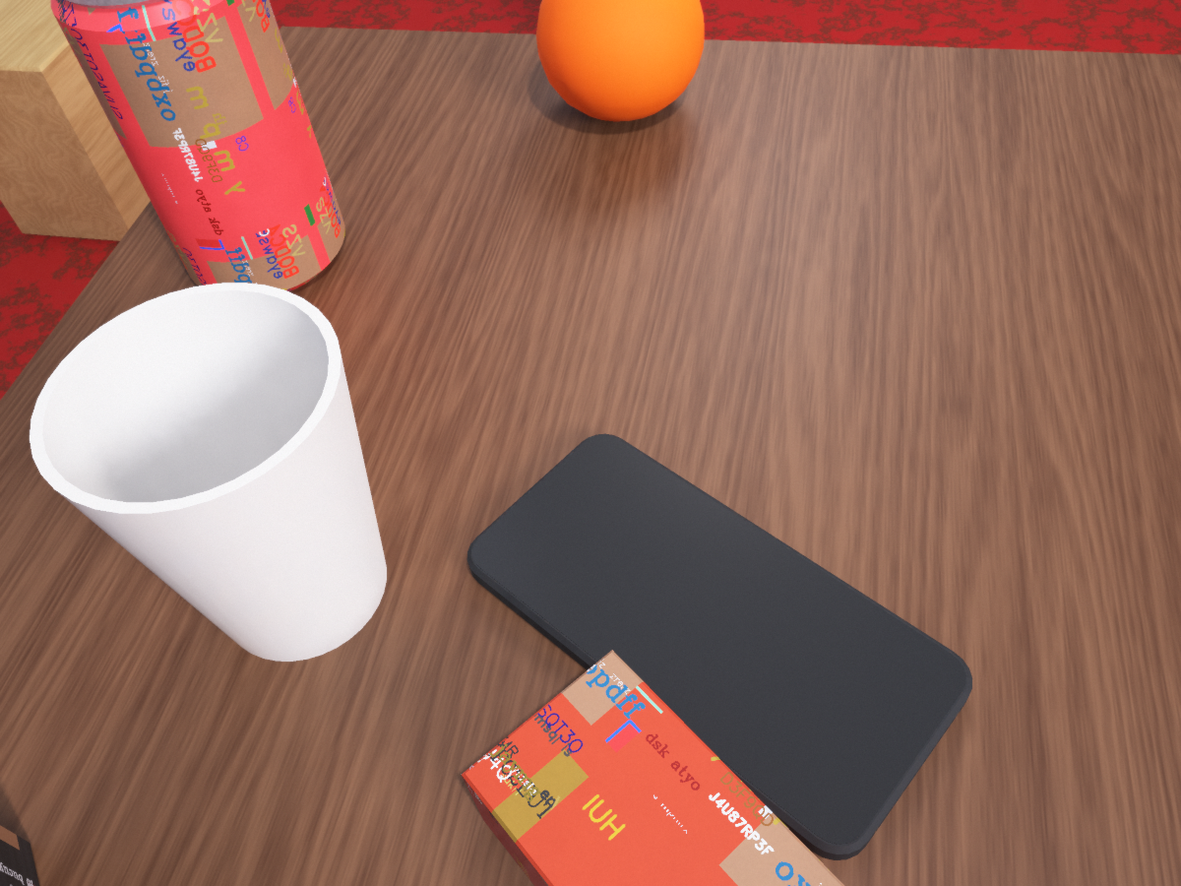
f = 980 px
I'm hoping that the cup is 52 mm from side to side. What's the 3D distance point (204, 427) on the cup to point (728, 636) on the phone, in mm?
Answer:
~165 mm
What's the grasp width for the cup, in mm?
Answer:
About 72 mm across.
